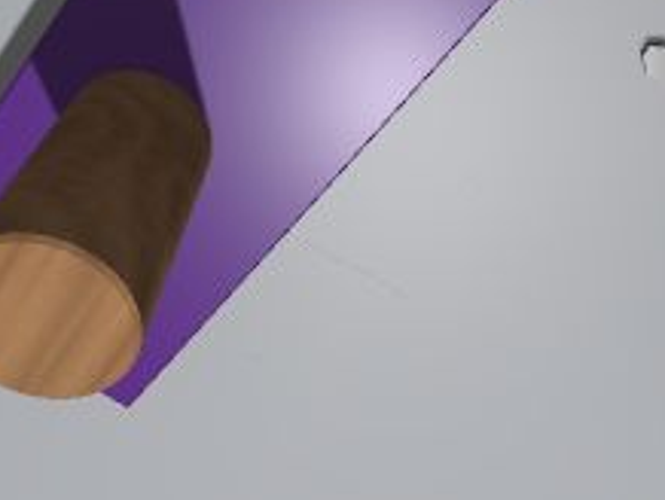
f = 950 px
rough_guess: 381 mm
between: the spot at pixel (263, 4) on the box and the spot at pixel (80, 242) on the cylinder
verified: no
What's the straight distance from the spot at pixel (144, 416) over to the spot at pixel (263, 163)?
101 mm
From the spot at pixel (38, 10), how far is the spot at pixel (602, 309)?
154 mm
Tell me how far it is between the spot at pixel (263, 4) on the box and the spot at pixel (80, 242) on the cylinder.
71 mm
